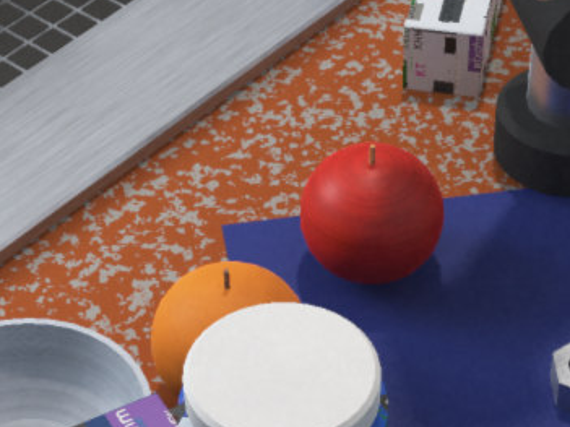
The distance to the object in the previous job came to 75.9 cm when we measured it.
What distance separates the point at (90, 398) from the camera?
82.7 cm
